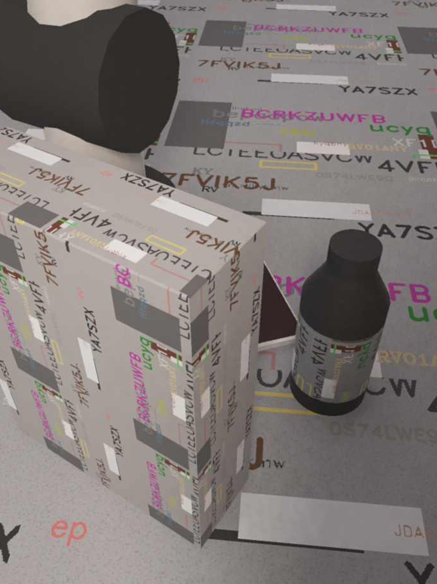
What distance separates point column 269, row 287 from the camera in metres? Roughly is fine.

0.47 metres

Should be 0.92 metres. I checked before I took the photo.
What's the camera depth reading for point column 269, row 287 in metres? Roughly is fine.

0.92 metres

